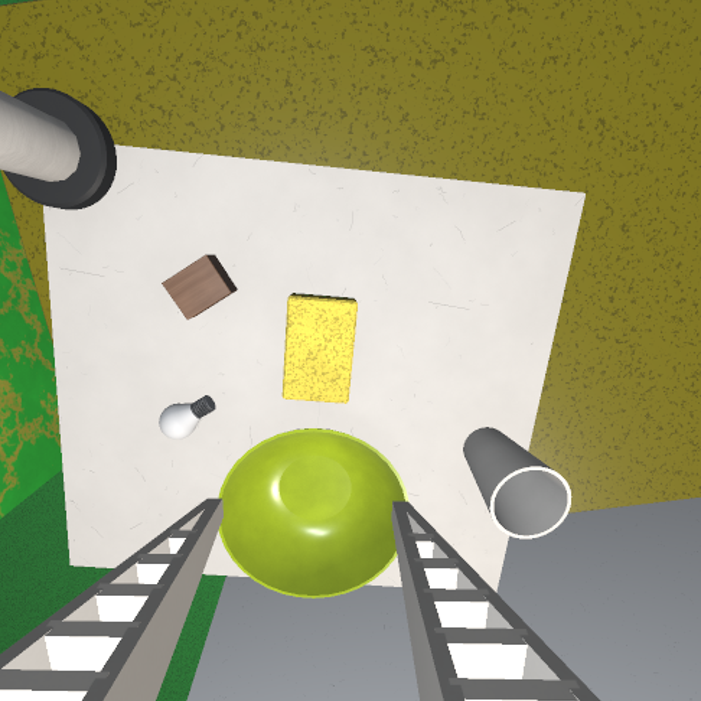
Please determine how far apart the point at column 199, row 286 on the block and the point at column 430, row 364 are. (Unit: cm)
about 22.6 centimetres
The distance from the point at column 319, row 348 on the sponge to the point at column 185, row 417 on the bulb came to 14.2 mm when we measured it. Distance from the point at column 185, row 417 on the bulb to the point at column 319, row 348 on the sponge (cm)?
I think there's been a mix-up: it looks like 14.2 centimetres, not 14.2 mm.
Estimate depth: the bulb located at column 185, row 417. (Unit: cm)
about 38.3 centimetres
